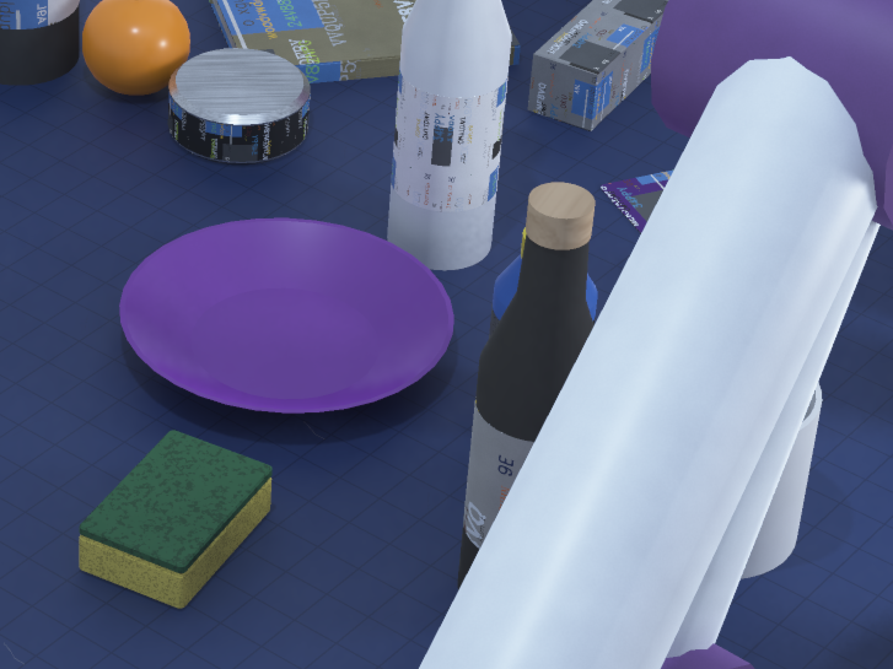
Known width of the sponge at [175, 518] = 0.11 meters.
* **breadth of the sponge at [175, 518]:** 0.11 meters
